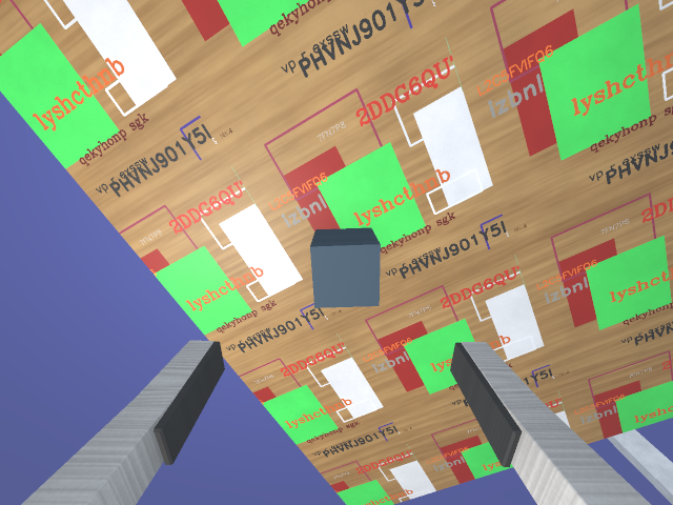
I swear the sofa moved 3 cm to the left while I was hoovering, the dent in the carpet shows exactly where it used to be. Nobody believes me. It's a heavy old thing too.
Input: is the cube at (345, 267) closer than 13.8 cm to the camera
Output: no
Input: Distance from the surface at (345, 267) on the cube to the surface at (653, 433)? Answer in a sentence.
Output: That's roughly 220 cm.
